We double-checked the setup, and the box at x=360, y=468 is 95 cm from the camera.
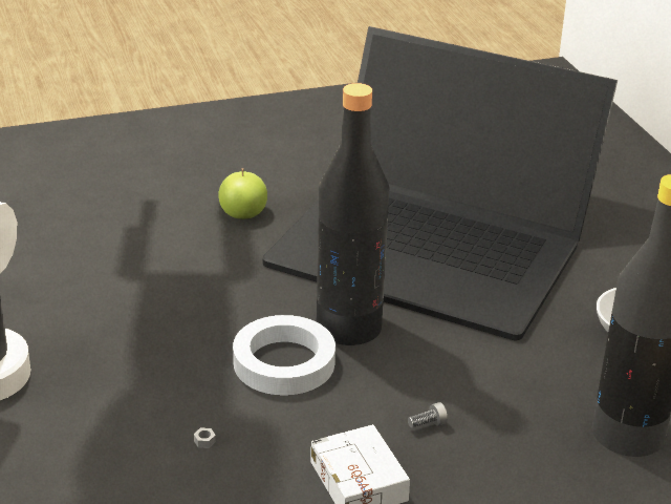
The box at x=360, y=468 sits 95 cm from the camera.
